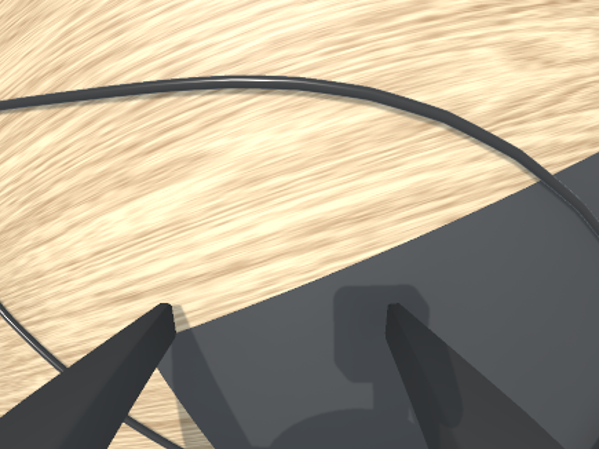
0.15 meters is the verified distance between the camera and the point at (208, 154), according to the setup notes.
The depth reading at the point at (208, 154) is 0.15 meters.
